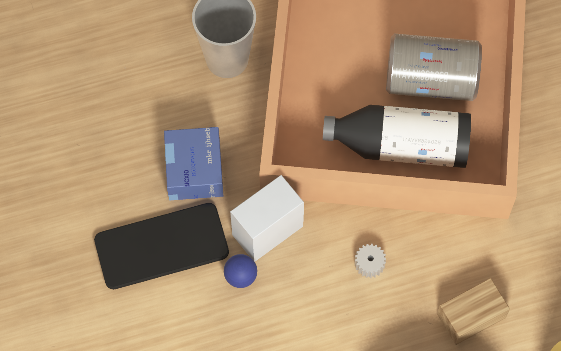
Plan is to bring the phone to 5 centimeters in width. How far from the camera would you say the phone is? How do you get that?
Real span ≈ 7.3 cm
Opposite edges: (153, 217), (169, 274)
Span in pixels = √((169 - 153)² + (274 - 217)²) = 59 px
Focal length ≈ 1610 px
Depth = focal length × real span / span in pixels = 1610 × 7.3 / 59 = 199.2 cm
